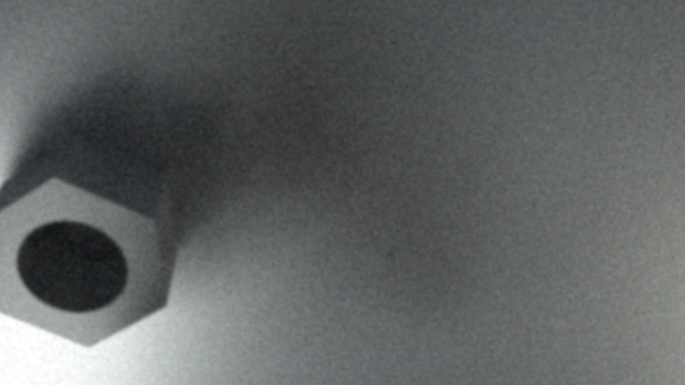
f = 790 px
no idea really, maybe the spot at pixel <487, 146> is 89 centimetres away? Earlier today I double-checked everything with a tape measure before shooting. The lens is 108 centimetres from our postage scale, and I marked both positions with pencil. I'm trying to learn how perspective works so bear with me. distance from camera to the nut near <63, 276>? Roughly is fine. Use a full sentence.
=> The camera sees the nut near <63, 276> at a depth of 15 centimetres.
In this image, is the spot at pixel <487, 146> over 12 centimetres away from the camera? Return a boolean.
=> True
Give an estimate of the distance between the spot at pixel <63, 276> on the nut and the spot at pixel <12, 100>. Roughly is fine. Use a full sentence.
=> The 3D distance between the spot at pixel <63, 276> on the nut and the spot at pixel <12, 100> comes to 4 centimetres.
